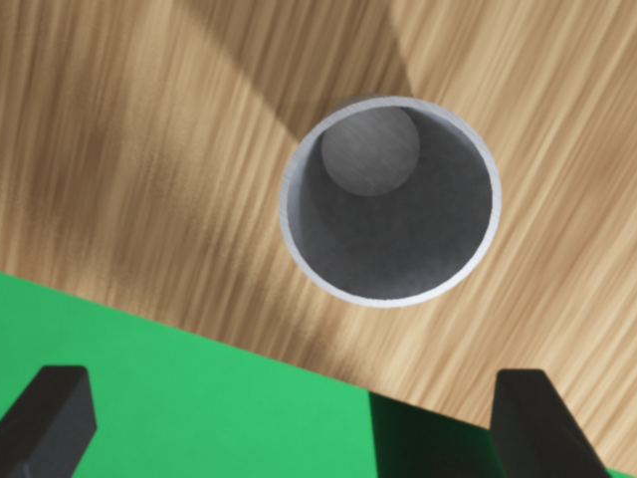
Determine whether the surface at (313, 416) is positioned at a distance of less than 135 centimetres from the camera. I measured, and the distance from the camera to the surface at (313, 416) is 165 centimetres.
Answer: no
